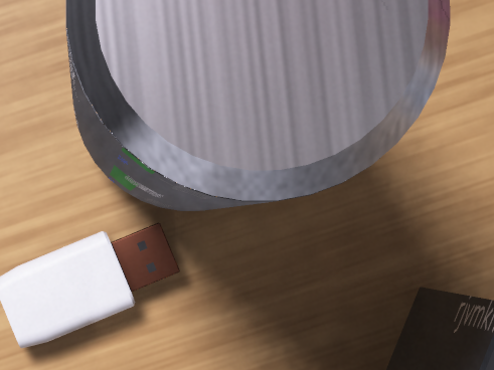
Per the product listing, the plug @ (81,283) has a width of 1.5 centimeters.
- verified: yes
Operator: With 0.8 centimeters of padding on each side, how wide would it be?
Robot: 3.1 centimeters
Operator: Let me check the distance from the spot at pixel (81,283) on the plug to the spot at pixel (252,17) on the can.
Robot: 11 centimeters
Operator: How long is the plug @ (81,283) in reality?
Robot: 3.3 centimeters
